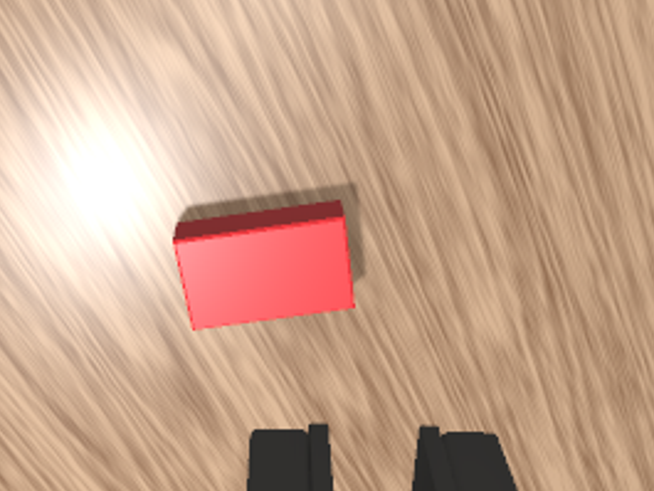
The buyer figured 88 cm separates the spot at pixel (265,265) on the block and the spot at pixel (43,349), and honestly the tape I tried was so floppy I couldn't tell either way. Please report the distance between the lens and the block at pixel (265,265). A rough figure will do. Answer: 21 cm
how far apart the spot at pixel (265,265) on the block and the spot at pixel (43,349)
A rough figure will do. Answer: 7 cm
